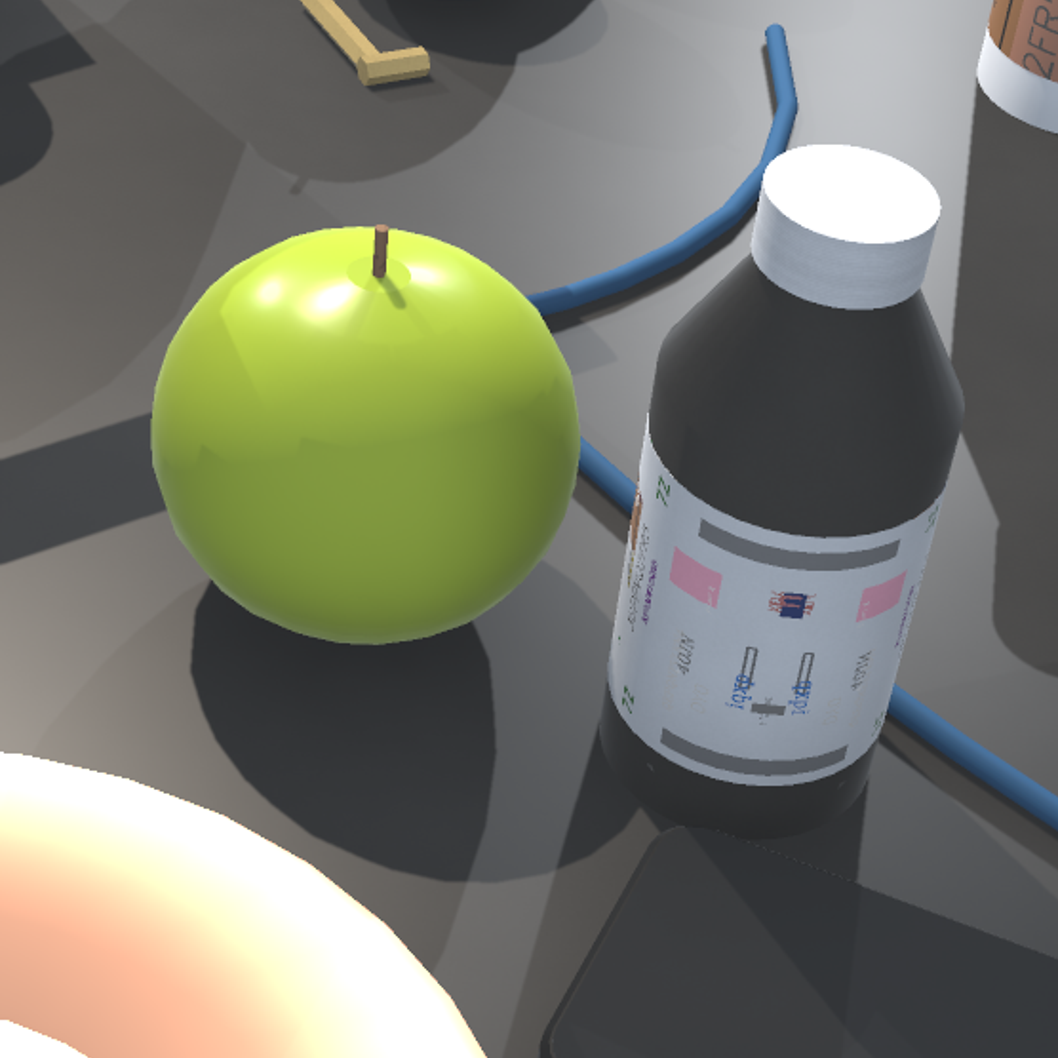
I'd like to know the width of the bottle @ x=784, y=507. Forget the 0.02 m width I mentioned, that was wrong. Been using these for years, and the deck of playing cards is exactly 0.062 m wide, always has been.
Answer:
0.054 m
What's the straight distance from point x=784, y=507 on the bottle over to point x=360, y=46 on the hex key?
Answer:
0.297 m
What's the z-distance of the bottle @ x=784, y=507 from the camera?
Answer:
0.421 m
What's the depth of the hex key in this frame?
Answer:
0.661 m
